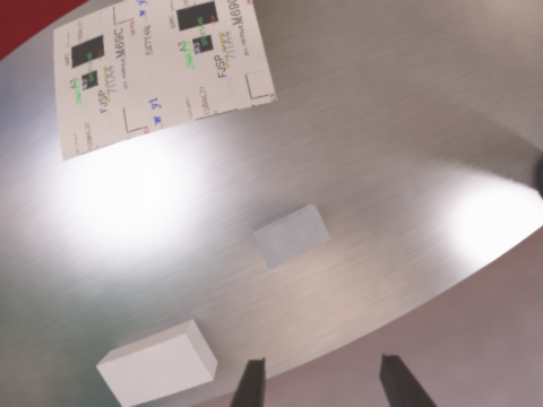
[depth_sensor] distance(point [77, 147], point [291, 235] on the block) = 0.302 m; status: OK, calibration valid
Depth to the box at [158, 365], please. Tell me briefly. The depth is 0.354 m.
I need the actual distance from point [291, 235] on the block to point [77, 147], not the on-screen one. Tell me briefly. I'll go with the given 0.302 m.
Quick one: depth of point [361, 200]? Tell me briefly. 0.406 m from the camera.
